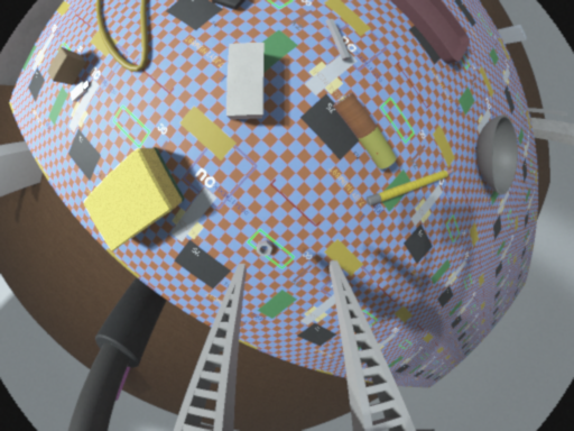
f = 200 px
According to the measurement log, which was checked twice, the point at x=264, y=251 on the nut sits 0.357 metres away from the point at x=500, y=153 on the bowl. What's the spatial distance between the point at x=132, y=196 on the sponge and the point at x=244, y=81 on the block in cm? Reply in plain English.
11.4 cm
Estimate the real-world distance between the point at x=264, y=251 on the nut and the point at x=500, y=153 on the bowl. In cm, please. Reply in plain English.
Straight line: 35.7 cm.
